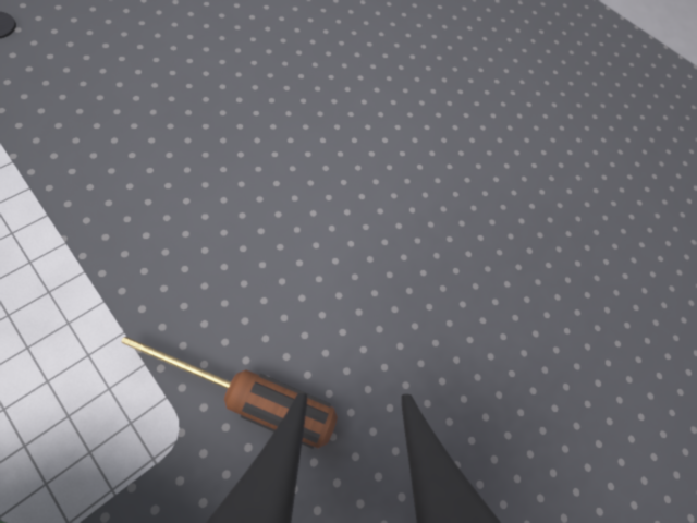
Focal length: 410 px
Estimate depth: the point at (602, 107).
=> 30.2 centimetres
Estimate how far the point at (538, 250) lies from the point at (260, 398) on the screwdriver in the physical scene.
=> 18.5 centimetres
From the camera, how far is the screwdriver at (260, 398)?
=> 18.2 centimetres
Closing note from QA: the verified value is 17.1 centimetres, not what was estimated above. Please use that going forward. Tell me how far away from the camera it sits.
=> 17.1 centimetres
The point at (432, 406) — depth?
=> 19.9 centimetres
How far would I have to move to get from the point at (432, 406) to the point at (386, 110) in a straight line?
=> 17.5 centimetres
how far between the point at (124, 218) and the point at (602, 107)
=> 31.3 centimetres
